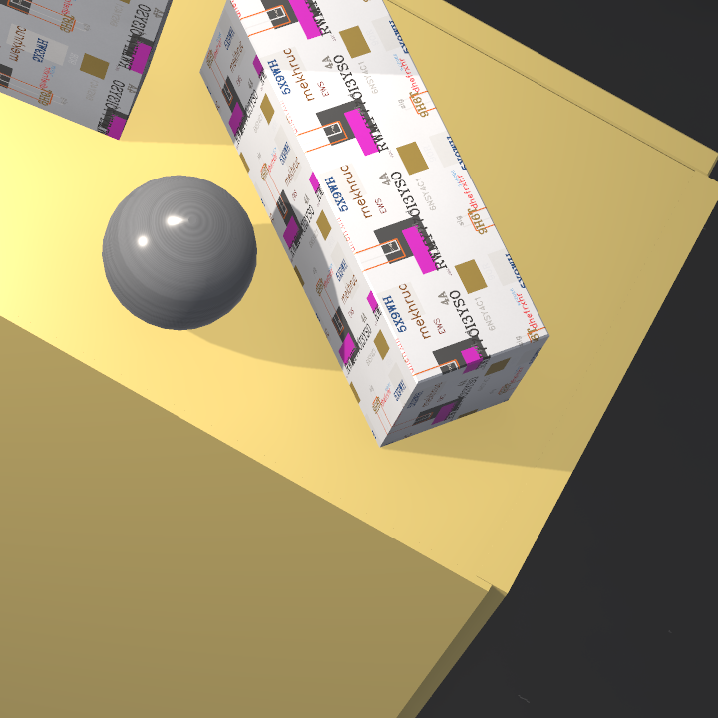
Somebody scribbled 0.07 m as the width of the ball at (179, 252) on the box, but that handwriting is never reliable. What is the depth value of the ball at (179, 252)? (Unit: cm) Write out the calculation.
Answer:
Real span ≈ 6.5 cm
Edges: (107, 228), (253, 277)
Span in the image = √((253 - 107)² + (277 - 228)²) = 154 px
Focal length ≈ 3890 px
Depth = focal length × real span / span in the image = 3890 × 6.5 / 154 = 164.2 cm
